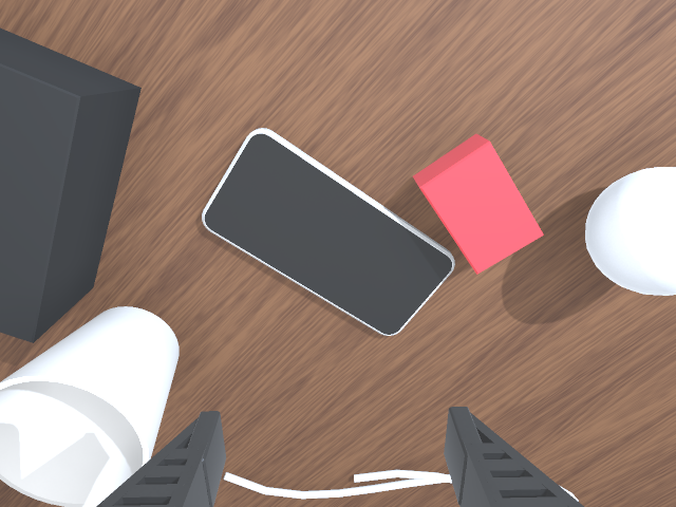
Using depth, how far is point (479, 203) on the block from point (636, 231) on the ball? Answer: Straight-line distance, point (479, 203) on the block to point (636, 231) on the ball: 7.3 cm.
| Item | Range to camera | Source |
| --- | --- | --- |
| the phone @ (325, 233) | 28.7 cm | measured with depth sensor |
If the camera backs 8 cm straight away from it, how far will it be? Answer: Going by the figure you gave, it's 36.7 cm.
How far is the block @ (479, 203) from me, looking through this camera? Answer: The camera is separated from the block @ (479, 203) by 25.8 cm.
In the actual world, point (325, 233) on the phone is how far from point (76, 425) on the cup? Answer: As the crow flies, point (325, 233) on the phone to point (76, 425) on the cup is 20.7 cm.
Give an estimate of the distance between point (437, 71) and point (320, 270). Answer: Point (437, 71) and point (320, 270) are 13.9 cm apart.
